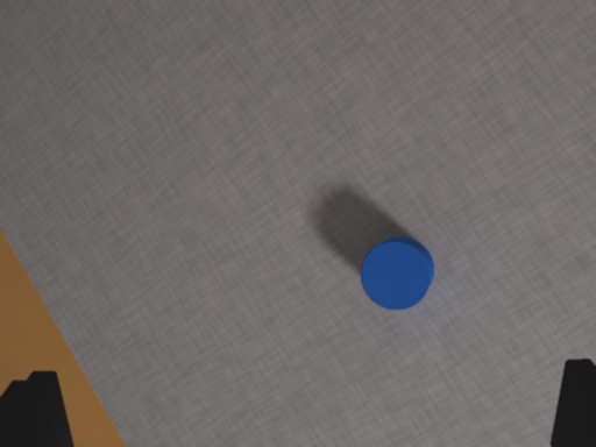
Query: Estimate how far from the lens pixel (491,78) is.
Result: Close to 323 millimetres.
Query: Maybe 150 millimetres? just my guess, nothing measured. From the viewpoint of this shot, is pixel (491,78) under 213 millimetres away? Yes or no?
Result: no
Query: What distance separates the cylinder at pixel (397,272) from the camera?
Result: The depth is 314 millimetres.
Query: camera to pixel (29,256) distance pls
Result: Roughly 424 millimetres from the viewpoint.
